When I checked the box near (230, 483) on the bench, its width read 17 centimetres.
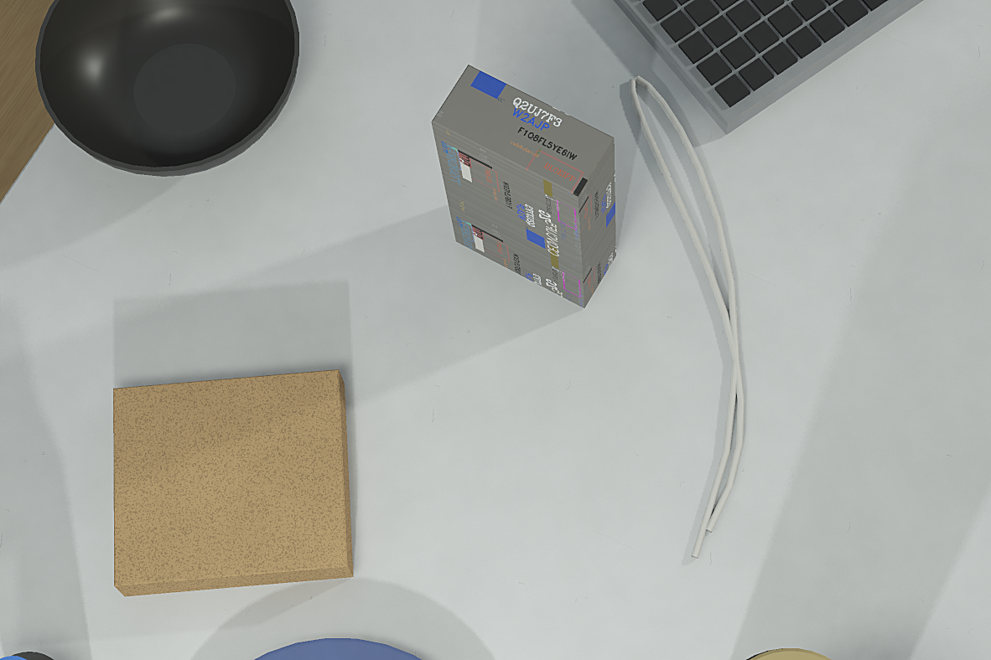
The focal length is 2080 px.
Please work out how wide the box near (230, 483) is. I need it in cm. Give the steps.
Actual span ~ 17.0 cm (given)
No estimate is needed, so the answer is 17.0 cm.
